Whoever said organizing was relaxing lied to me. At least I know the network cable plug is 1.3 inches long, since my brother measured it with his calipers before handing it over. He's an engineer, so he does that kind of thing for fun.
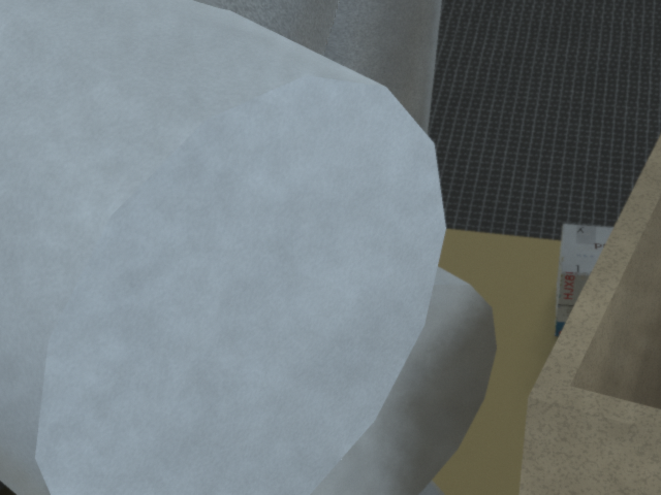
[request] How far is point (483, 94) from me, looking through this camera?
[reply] ~105.6 inches
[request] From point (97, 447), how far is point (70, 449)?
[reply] ~0.2 inches
